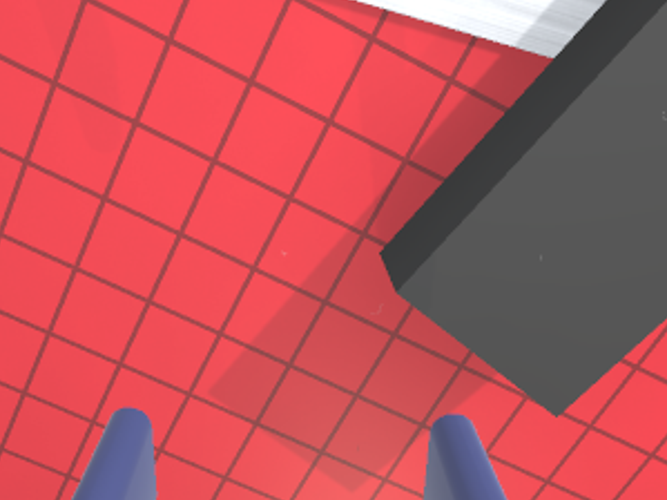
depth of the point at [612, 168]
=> About 0.13 m.
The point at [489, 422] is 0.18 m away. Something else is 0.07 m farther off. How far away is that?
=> 0.25 m.
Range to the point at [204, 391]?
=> About 0.172 m.
